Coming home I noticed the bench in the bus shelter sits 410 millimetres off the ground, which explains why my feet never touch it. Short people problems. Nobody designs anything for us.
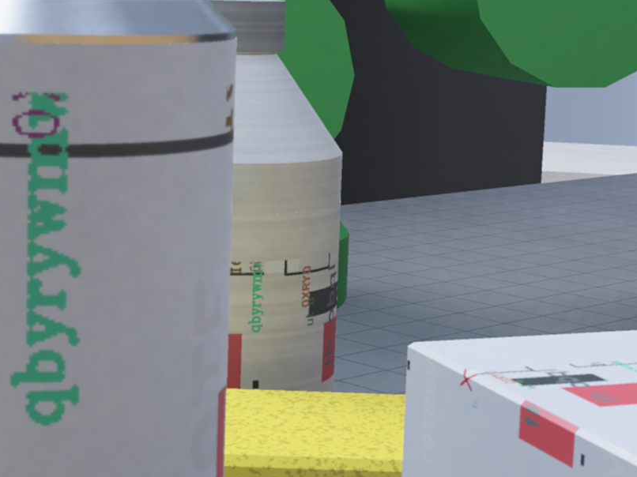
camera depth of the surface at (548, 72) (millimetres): 661
